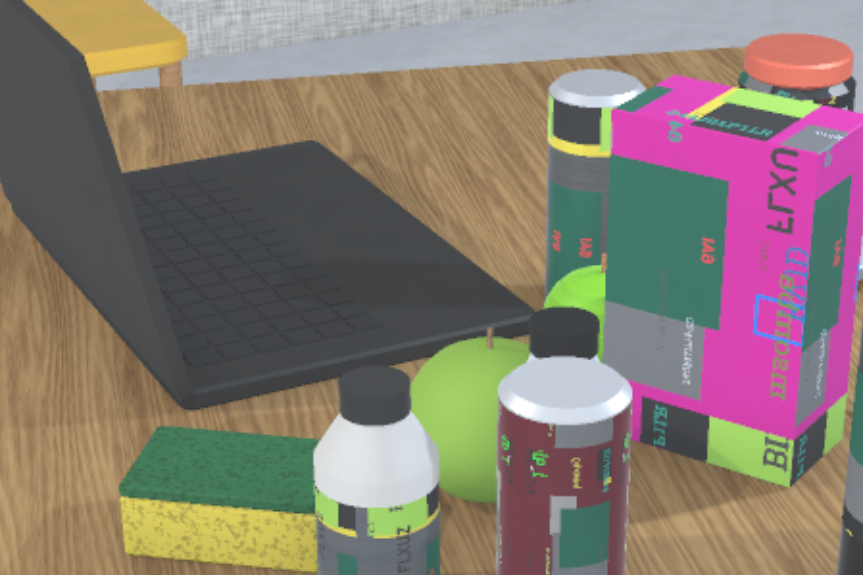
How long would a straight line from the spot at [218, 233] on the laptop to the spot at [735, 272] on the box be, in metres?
~0.394 m

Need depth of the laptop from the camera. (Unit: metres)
~1.252 m

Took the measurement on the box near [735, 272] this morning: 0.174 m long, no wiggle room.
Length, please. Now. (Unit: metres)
0.174 m

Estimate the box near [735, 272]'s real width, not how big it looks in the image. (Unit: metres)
~0.116 m

